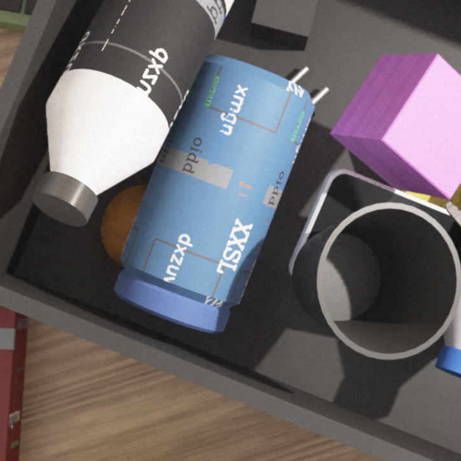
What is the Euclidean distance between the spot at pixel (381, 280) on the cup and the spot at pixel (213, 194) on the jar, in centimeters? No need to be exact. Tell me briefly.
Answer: It comes to 12 cm.
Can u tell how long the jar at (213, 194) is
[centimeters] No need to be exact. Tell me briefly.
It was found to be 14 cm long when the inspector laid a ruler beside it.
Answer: That's given as 14 cm.
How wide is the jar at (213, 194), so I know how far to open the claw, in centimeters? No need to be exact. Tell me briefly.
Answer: 7 cm
